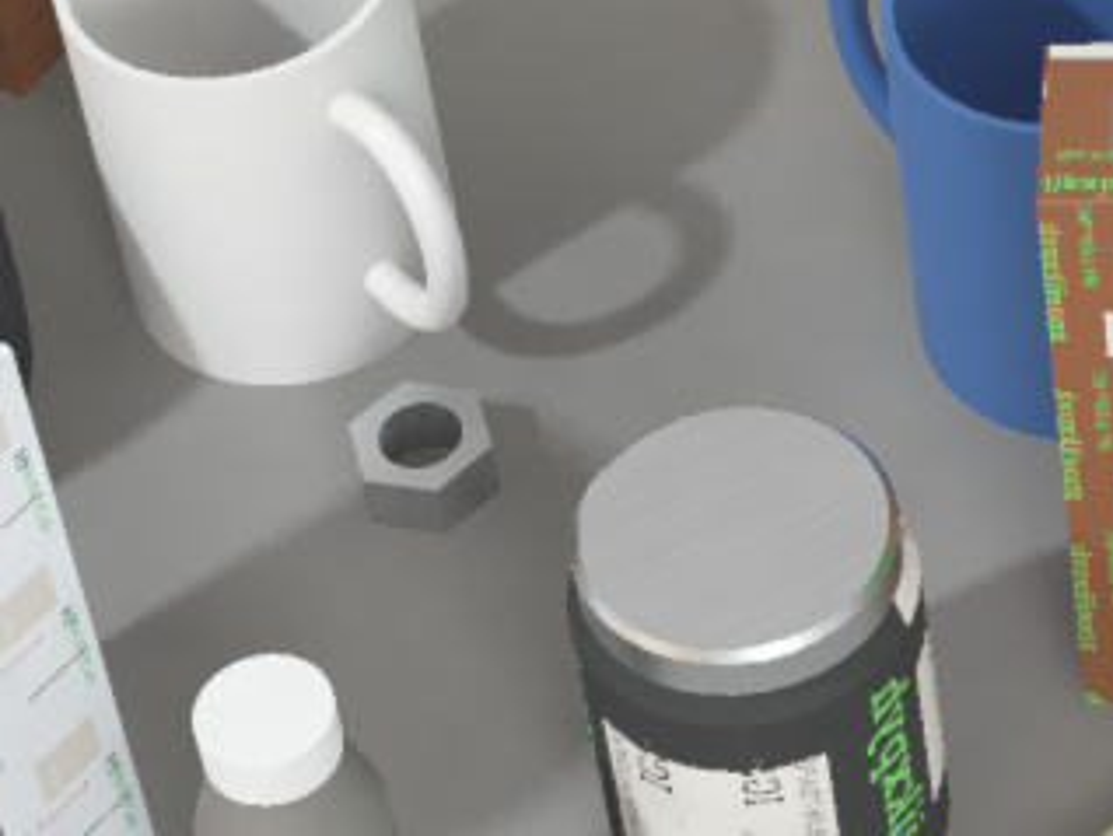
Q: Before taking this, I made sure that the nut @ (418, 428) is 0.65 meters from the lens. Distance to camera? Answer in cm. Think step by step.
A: Depth = 65.0 cm (your figure)
There's nothing to calculate: the depth is 65.0 cm.
